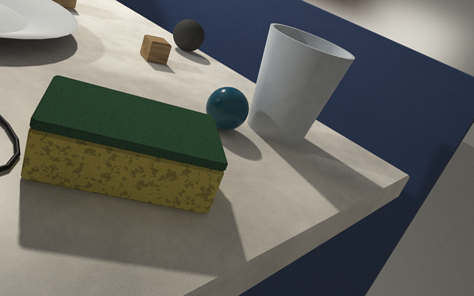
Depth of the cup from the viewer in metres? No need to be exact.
0.41 meters
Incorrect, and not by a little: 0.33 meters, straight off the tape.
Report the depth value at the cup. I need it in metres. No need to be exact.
0.33 meters
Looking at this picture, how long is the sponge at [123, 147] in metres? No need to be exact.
0.09 meters
